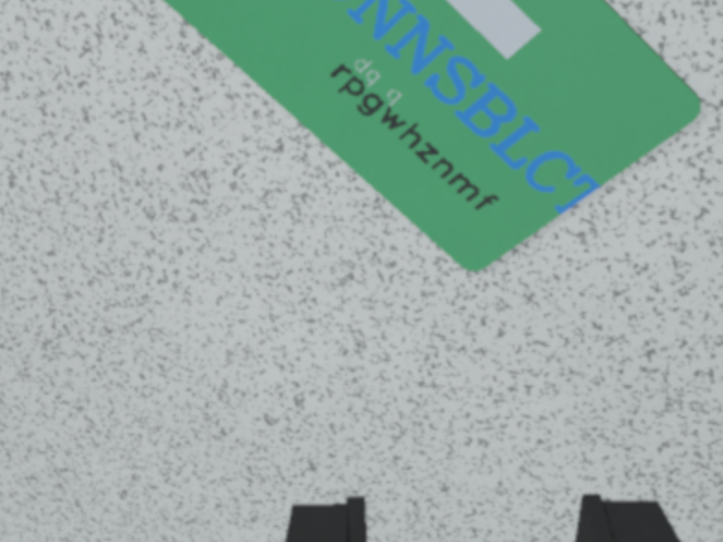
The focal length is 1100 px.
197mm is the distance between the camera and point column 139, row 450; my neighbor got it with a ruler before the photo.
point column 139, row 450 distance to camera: 197mm
